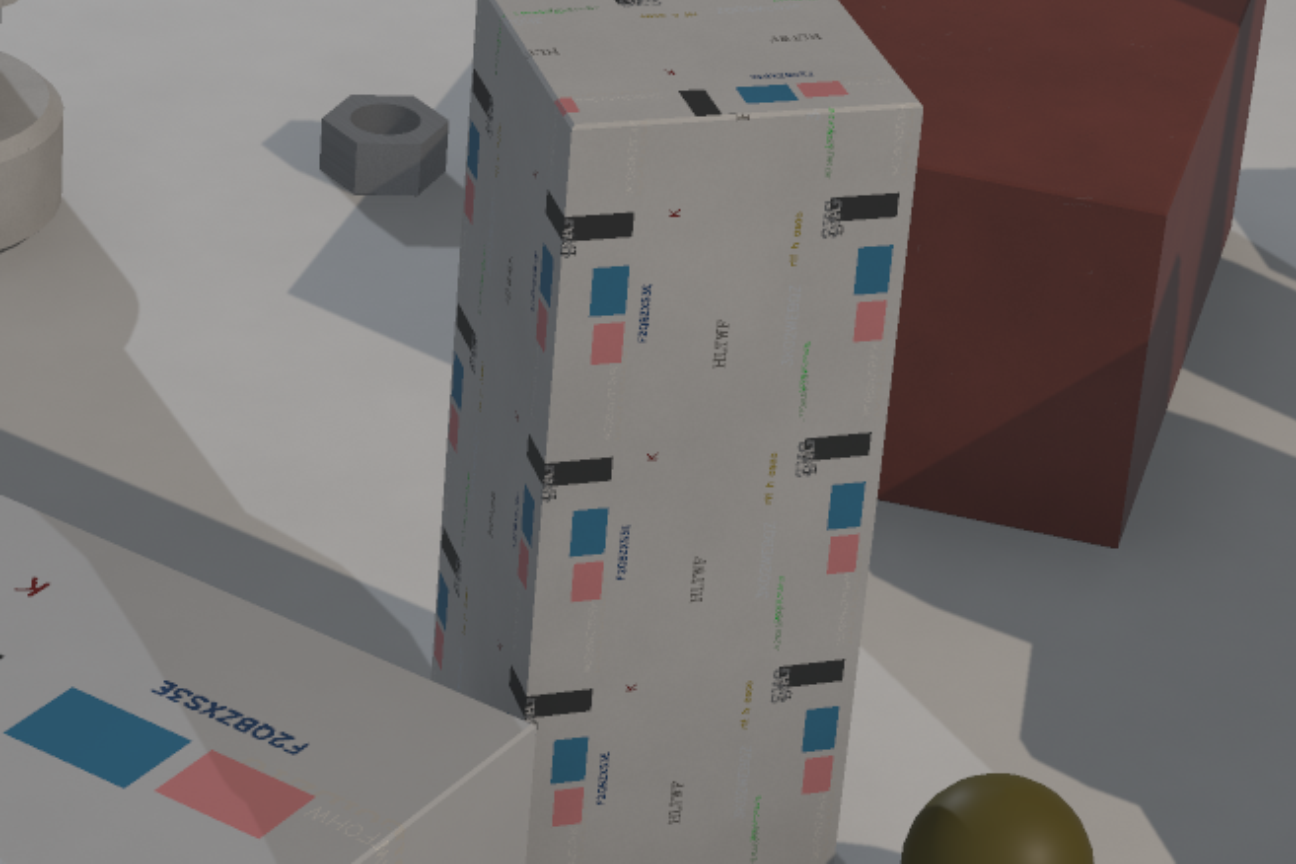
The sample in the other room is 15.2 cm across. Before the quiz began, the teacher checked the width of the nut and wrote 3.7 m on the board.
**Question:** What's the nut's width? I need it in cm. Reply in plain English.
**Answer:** It looks closer to 3.7 cm, so I'd double-check that 3.7 m.

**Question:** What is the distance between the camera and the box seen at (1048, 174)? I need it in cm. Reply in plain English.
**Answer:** Maybe 106 cm.

